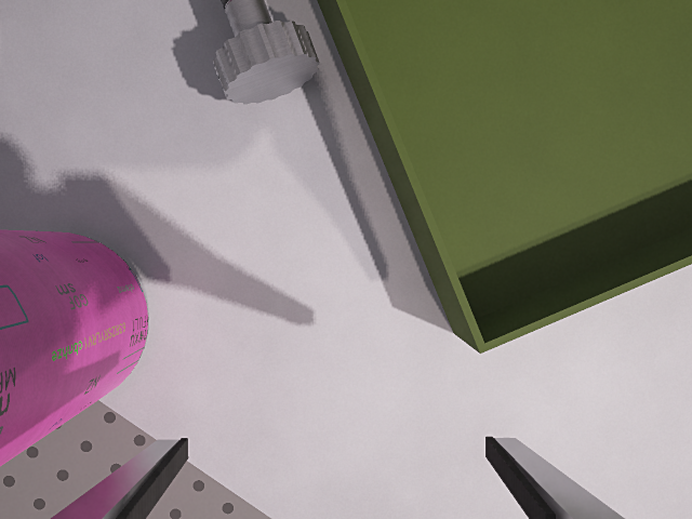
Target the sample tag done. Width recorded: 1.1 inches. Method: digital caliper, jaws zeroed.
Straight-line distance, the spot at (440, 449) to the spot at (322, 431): 2.1 inches.
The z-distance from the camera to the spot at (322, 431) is 7.7 inches.
